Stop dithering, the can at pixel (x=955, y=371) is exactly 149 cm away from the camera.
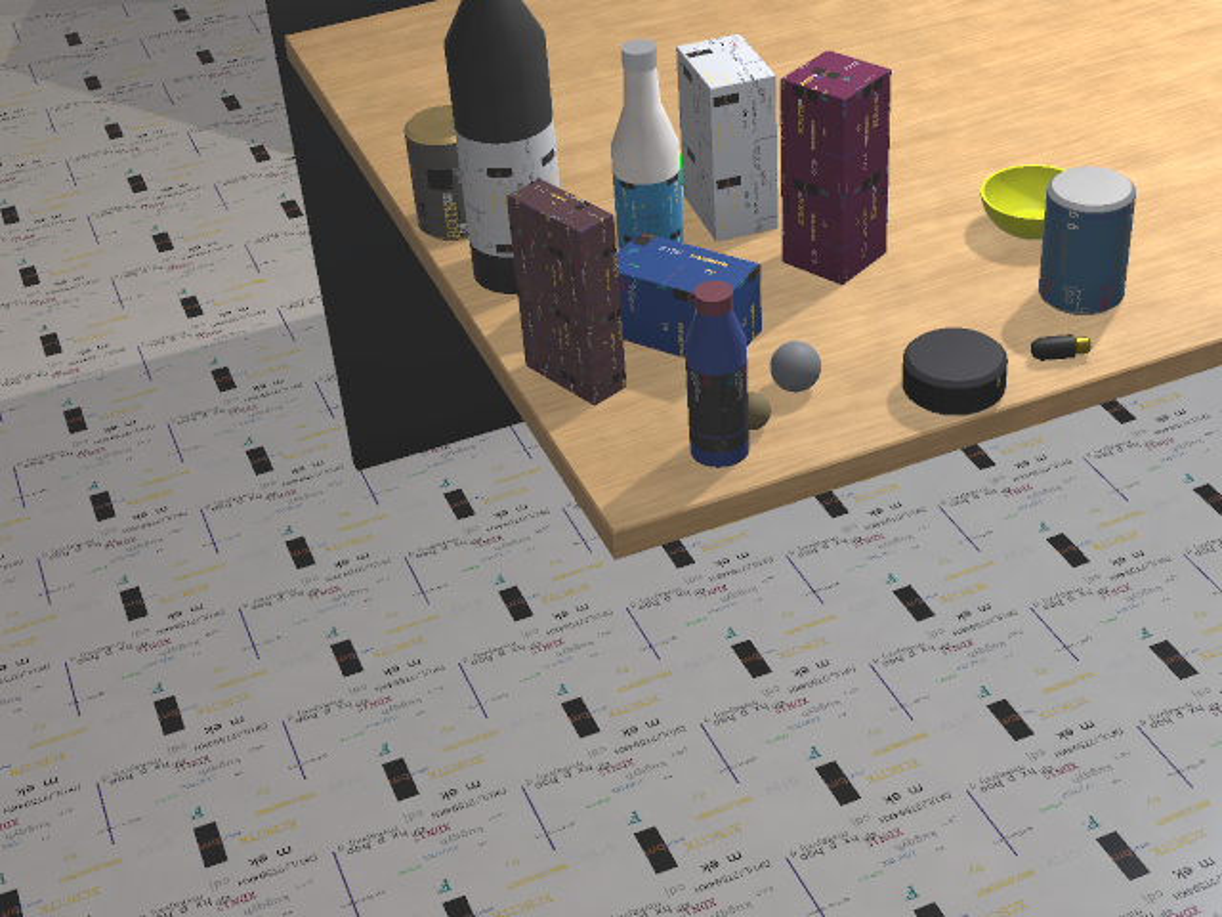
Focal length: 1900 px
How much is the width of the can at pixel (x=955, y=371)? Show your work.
Distance from the camera ≈ 149.0 cm (from the question)
Edge pixels: (904, 368), (1005, 375)
Span in pixels = √((1005 − 904)² + (375 − 368)²) = 101 px
Physical span = distance from the camera × span in pixels ÷ focal length = 149.0 × 101 ÷ 1900 = 7.9 cm
